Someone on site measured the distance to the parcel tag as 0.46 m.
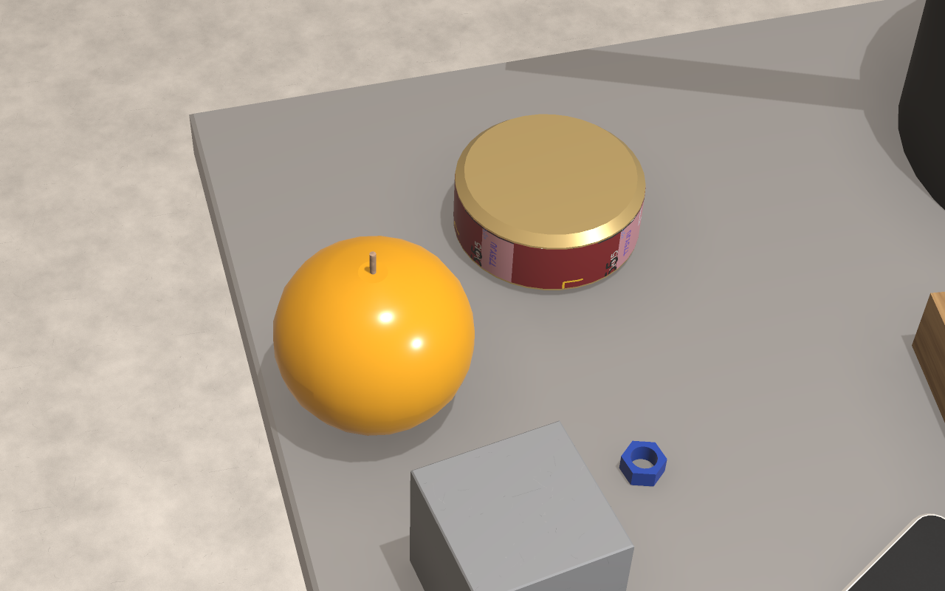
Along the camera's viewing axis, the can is 0.72 m out.
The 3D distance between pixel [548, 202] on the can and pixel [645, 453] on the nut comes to 0.12 m.
